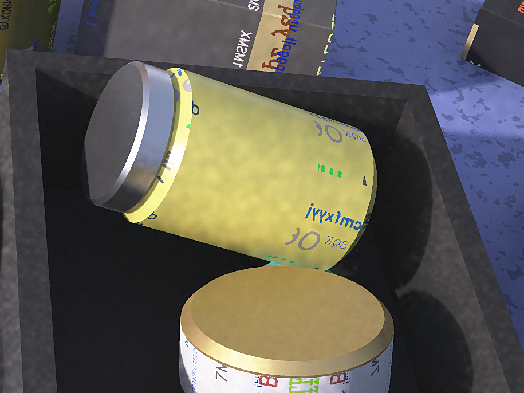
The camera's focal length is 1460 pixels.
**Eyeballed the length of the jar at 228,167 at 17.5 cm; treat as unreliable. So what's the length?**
Roughly 12.7 cm.

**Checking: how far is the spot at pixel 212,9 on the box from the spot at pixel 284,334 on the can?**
Roughly 23.5 cm.

